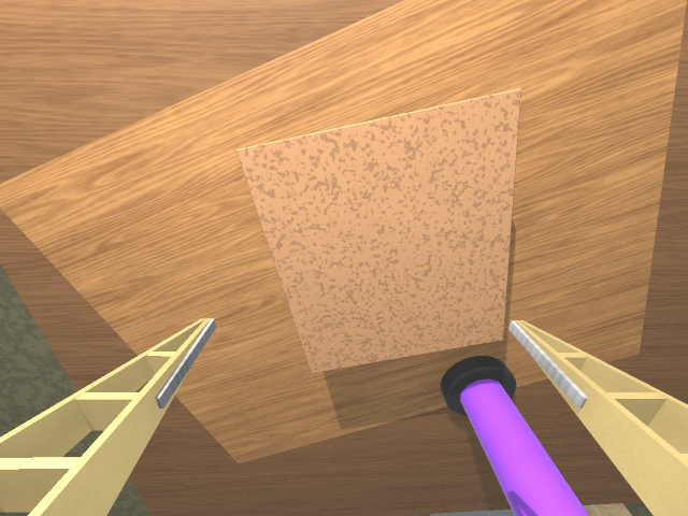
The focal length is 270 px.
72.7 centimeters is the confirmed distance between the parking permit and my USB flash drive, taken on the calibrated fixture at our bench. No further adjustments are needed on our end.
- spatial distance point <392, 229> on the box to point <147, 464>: 51.1 centimeters
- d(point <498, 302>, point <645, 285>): 21.6 centimeters
